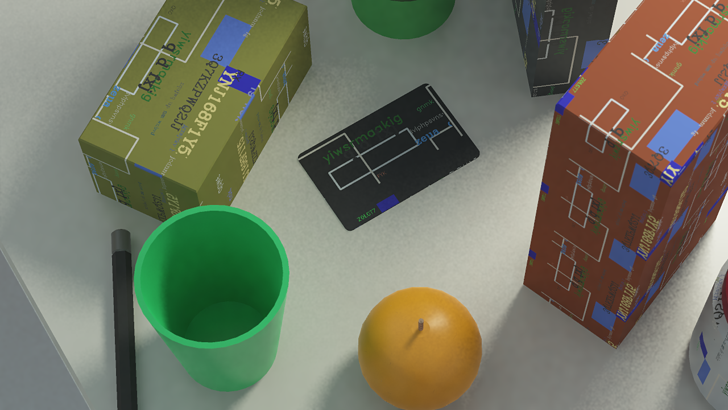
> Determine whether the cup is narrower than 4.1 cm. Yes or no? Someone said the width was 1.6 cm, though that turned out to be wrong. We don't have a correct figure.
No.
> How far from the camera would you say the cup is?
About 88.4 cm from the camera.
